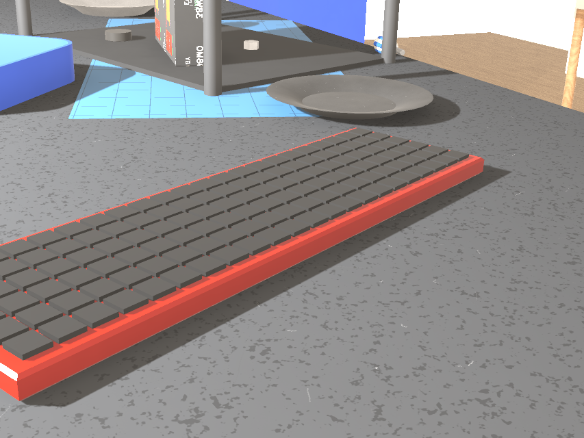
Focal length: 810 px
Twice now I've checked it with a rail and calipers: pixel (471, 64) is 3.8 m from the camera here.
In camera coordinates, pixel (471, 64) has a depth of 3.8 m.
